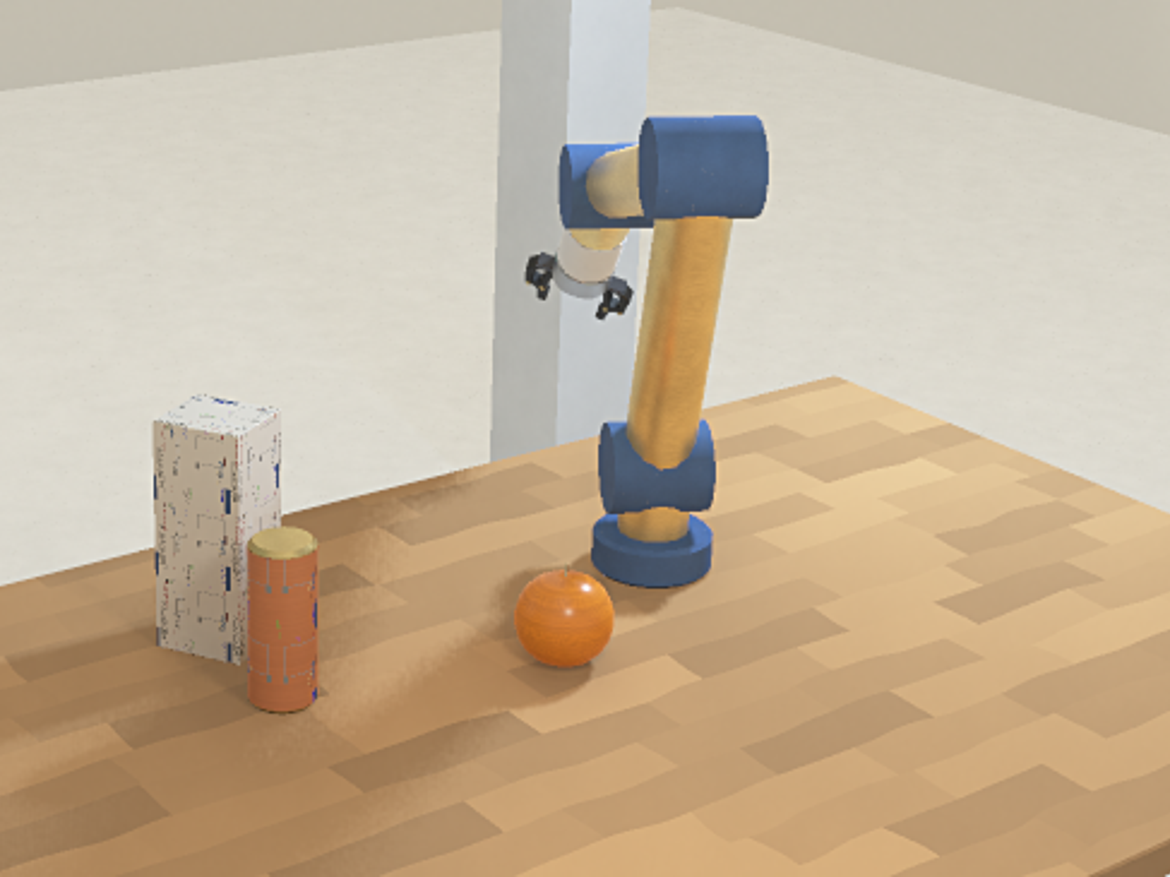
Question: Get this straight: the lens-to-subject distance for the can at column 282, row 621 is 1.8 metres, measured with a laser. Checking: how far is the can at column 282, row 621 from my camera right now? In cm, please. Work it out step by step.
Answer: Distance = 180.0 cm (as stated)
So the depth is 180.0 cm.
